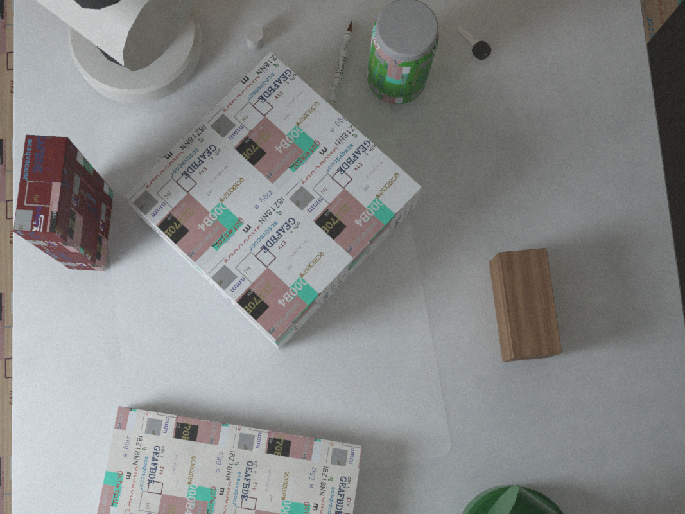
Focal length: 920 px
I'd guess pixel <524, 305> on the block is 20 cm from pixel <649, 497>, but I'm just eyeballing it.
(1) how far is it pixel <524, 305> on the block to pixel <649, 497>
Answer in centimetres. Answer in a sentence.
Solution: I get 23.1 centimetres.
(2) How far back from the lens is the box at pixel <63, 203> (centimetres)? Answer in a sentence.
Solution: The depth is 78.9 centimetres.
